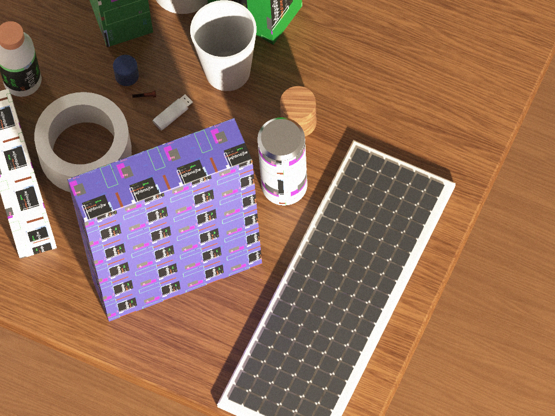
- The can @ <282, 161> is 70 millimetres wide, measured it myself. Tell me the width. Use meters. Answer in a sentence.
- The physical width of the can @ <282, 161> comes out to 0.07m.
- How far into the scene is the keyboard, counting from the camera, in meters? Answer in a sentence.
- The keyboard is at a depth of 4.08m.
